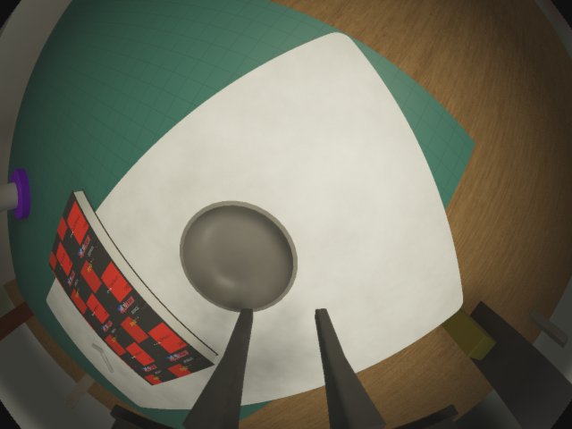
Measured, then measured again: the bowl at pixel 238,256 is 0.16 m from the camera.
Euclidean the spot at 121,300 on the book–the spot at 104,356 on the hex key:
0.215 m.
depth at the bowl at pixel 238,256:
0.16 m.
